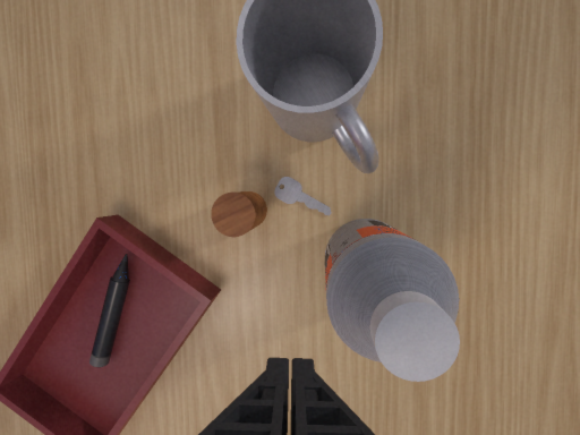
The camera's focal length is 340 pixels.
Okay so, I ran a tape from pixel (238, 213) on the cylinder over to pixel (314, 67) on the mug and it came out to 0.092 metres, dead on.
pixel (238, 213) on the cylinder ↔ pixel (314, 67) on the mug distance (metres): 0.092
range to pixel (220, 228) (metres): 0.166
